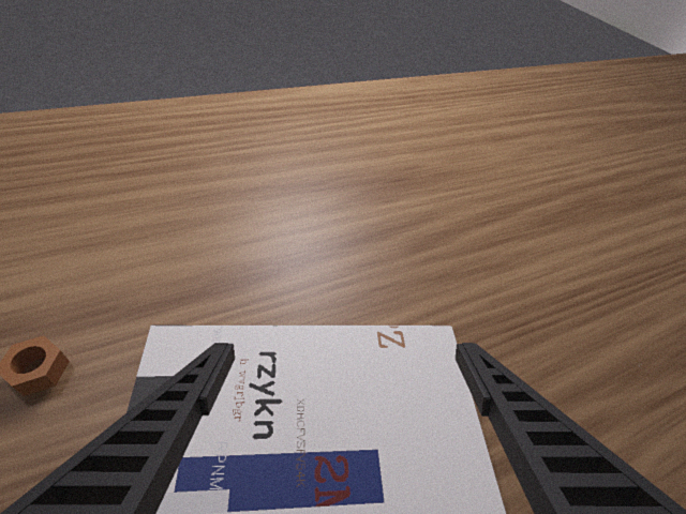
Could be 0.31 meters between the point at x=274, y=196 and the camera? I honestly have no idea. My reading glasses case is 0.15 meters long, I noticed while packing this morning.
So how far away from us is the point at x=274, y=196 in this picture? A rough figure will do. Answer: Depth: 0.35 meters.
